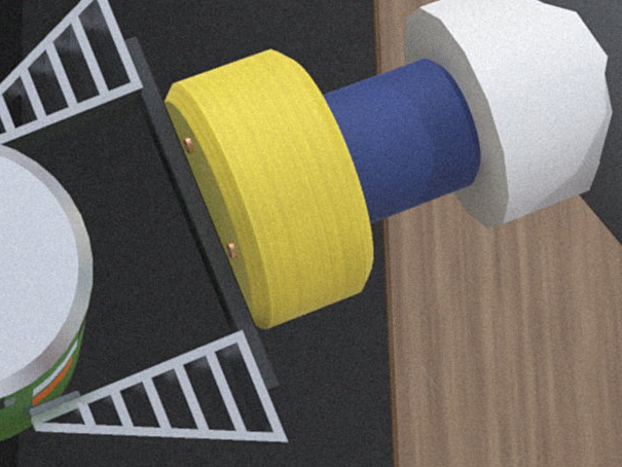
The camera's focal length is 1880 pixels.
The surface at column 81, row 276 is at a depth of 20 inches.
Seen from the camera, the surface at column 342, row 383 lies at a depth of 69 inches.
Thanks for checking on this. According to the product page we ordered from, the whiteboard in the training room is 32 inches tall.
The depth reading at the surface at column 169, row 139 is 22 inches.
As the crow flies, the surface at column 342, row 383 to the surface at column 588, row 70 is 48 inches.
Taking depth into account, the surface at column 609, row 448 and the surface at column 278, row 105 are 16 inches apart.
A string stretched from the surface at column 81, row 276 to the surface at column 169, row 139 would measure 3 inches.
